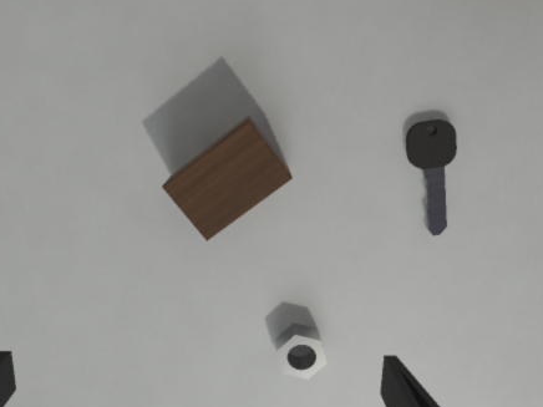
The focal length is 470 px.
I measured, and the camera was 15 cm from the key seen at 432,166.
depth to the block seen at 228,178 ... 13 cm
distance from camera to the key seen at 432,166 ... 15 cm
